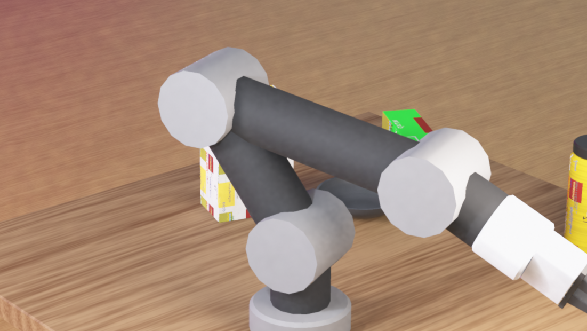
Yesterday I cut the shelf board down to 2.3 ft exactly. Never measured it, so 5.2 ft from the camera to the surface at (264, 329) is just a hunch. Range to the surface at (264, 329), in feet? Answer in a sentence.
That's 5.9 ft.
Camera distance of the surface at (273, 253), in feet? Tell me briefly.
5.8 ft.
